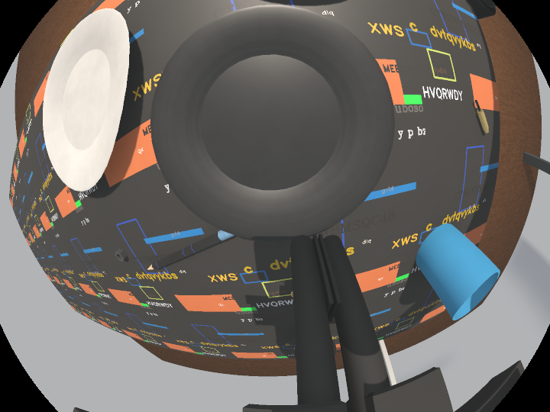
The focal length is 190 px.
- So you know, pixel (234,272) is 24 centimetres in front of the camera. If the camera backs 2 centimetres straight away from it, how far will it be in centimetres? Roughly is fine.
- 26 centimetres
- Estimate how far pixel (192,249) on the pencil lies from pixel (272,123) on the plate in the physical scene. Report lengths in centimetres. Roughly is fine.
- 17 centimetres
